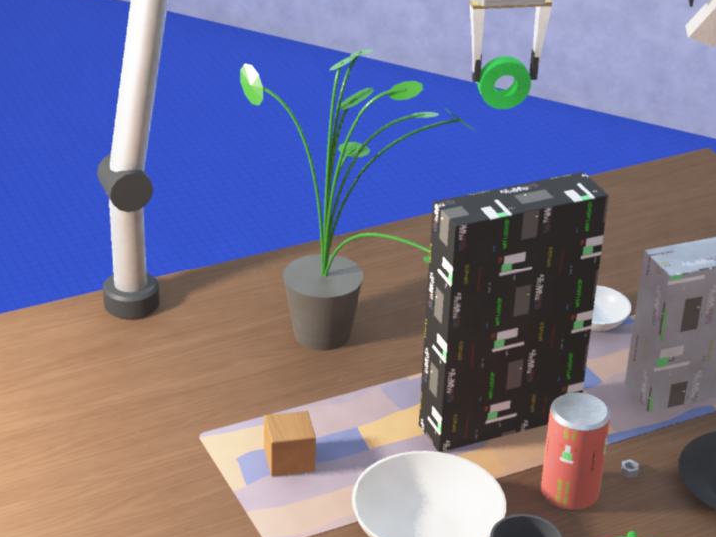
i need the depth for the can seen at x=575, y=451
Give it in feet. 5.9
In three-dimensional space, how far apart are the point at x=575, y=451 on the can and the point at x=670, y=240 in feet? 2.1
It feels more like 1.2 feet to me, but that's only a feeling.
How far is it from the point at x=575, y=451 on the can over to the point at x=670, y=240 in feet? 2.1
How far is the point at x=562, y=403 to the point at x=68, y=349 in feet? 2.1
